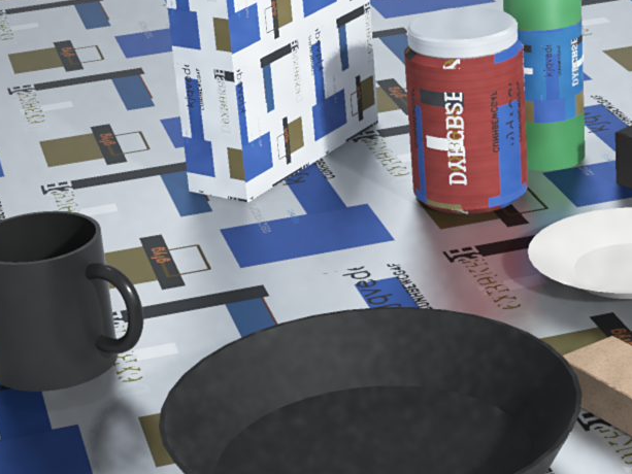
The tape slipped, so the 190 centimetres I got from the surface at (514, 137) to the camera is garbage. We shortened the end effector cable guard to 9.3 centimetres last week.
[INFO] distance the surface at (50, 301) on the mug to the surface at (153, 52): 68 centimetres.
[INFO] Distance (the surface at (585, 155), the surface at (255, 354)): 45 centimetres.
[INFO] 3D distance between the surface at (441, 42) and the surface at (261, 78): 16 centimetres.
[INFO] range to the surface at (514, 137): 141 centimetres.
